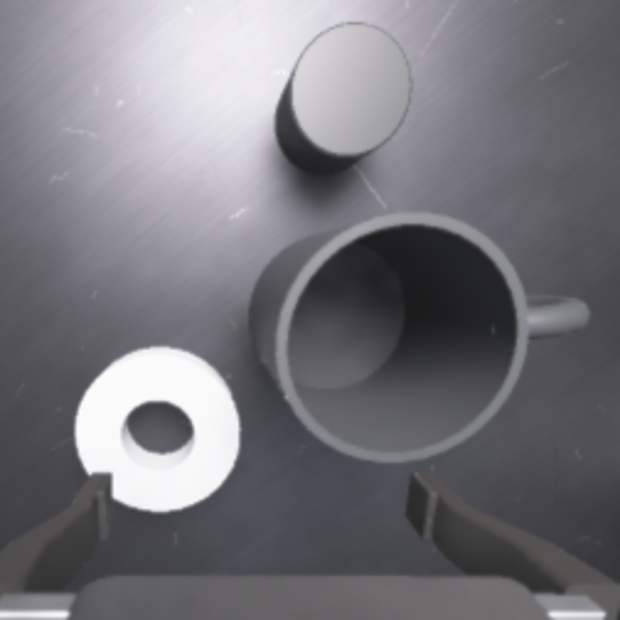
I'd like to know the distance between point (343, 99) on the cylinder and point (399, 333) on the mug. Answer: 4in
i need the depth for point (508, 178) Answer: 9in
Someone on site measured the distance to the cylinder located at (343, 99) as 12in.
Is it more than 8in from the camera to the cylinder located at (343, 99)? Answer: yes
